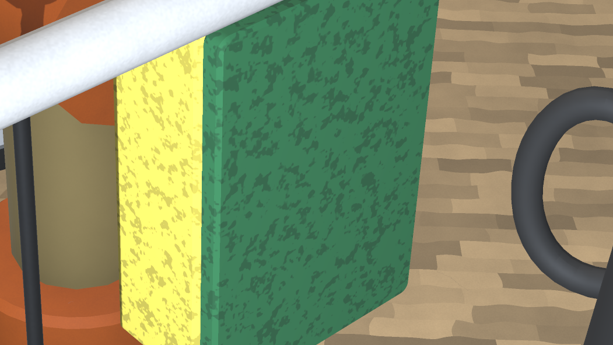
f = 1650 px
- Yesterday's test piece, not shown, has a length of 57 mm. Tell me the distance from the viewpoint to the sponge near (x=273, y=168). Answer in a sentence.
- The depth of the sponge near (x=273, y=168) is 353 mm.
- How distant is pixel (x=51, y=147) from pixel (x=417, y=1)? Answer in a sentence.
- In the real scene, pixel (x=417, y=1) and pixel (x=51, y=147) are separated by 423 mm, point to point.
